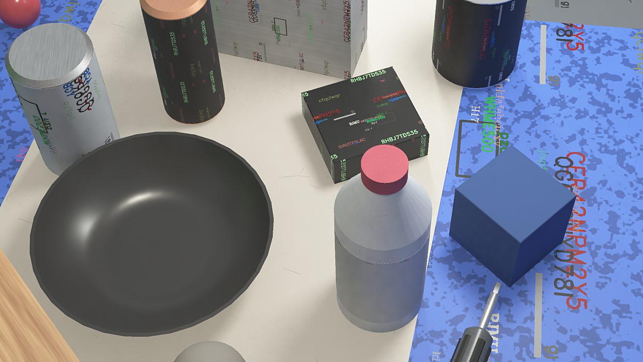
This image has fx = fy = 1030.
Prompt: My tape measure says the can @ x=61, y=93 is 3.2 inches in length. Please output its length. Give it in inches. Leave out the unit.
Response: 3.2

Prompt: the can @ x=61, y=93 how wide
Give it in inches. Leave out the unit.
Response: 1.9

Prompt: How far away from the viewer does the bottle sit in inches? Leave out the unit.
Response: 20

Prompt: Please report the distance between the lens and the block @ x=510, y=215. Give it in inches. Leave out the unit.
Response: 22.4

